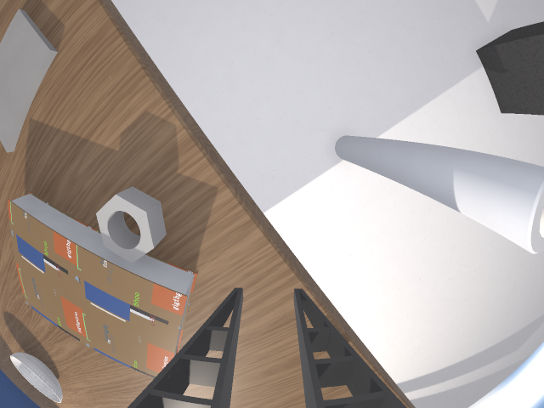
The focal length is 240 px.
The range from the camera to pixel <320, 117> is 81.4 cm.
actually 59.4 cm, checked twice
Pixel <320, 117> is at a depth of 59.4 cm.
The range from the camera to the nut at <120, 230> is 10.1 cm.
